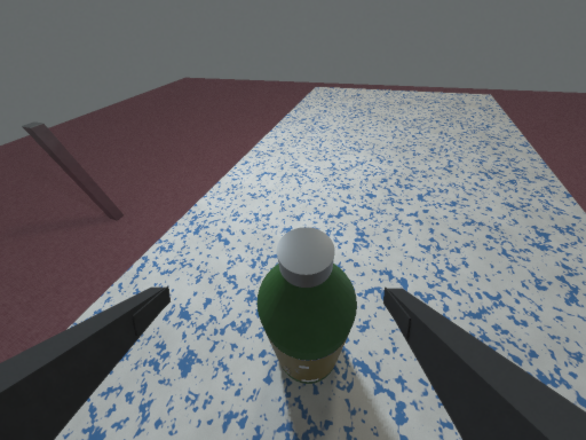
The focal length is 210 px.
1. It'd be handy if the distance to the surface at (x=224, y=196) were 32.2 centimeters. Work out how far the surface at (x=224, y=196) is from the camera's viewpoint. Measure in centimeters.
Close to 43.9 centimeters.
